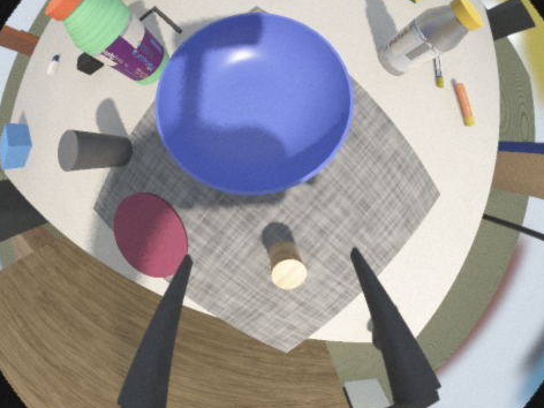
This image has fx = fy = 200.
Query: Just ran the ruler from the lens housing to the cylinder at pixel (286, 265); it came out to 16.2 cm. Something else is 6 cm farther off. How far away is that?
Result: 22.2 cm
